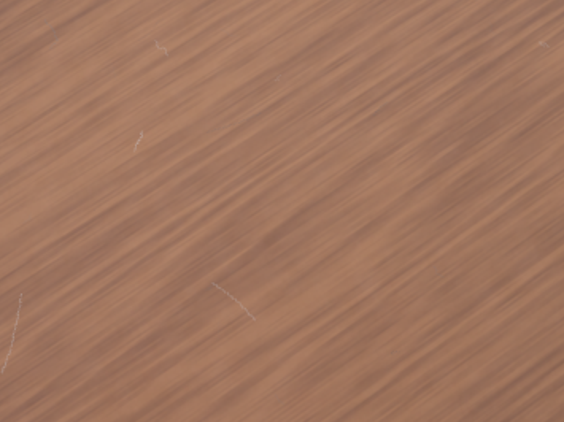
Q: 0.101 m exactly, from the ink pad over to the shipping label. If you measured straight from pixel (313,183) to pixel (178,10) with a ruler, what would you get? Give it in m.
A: 0.057 m
